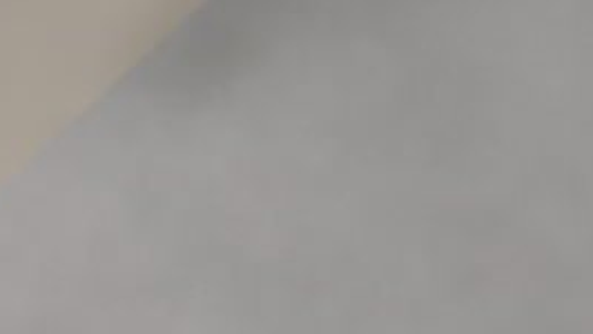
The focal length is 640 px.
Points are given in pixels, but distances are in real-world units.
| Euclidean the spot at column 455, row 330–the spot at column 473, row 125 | 4.6 centimetres |
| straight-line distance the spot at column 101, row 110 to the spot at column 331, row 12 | 5 centimetres |
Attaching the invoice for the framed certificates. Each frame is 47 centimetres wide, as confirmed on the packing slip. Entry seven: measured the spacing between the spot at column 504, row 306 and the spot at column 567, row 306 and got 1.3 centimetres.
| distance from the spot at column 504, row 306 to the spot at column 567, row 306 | 1.3 centimetres |
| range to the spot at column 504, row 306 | 14.6 centimetres |
